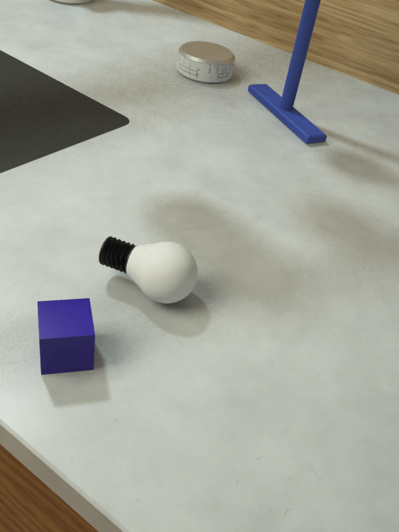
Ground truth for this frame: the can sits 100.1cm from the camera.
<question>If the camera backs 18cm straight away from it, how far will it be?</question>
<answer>118.1cm</answer>
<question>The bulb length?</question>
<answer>9.1cm</answer>
